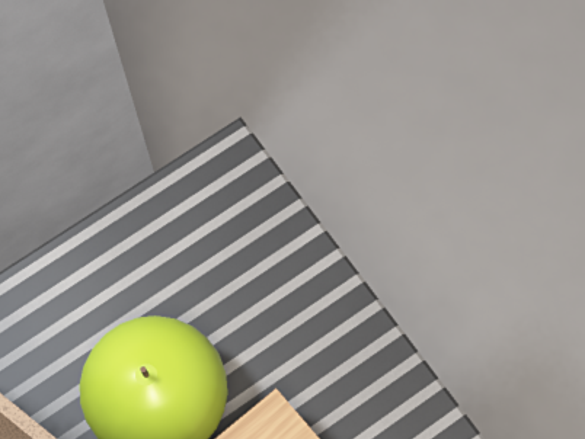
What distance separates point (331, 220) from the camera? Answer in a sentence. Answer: Relative to the camera, point (331, 220) sits at a depth of 125.5 cm.
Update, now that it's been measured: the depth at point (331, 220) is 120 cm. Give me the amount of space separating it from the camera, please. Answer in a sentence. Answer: The range from the camera to point (331, 220) is 120 cm.
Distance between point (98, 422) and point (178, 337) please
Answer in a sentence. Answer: The Euclidean distance from point (98, 422) to point (178, 337) measures 4.5 cm.
